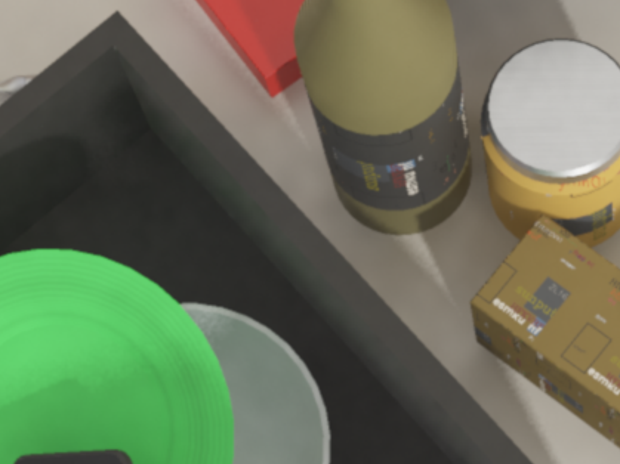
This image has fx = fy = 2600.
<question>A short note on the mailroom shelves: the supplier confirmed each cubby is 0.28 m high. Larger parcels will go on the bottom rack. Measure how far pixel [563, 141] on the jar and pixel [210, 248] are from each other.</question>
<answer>About 0.22 m.</answer>
